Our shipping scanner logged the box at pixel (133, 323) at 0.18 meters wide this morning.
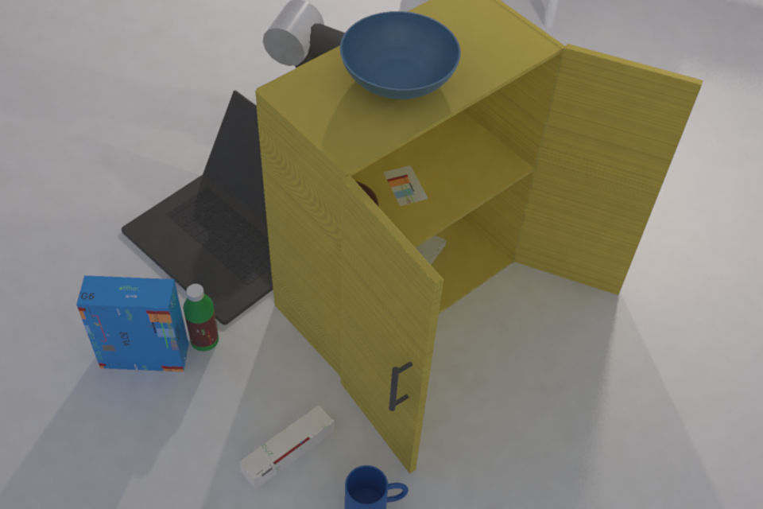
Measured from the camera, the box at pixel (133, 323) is 1.69 meters away.
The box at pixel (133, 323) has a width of 0.18 meters.
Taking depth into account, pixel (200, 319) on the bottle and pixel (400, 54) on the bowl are 0.62 meters apart.
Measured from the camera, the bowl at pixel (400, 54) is 1.53 meters away.
